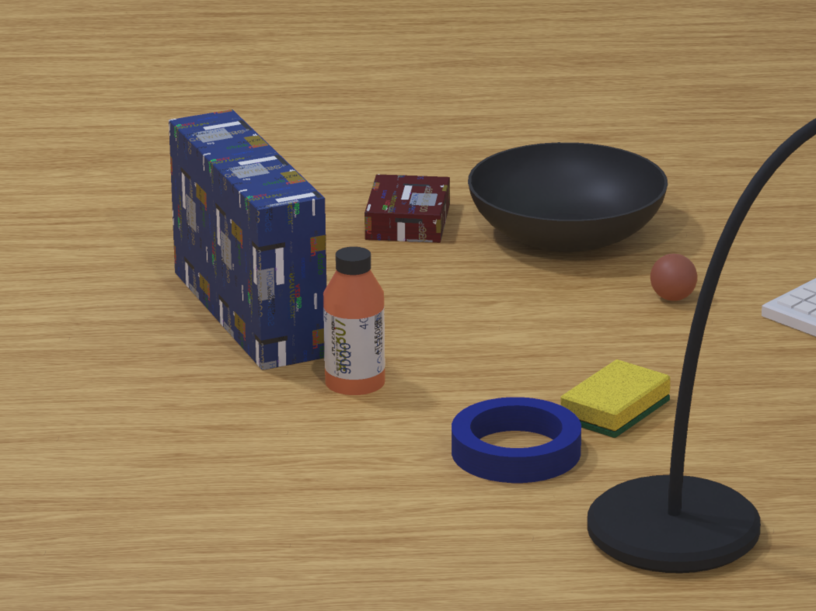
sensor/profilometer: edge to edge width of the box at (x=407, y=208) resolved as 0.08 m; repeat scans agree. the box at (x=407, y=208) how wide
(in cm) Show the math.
Actual span ~ 8.0 cm (as stated)
No estimate is needed, so the answer is 8.0 cm.
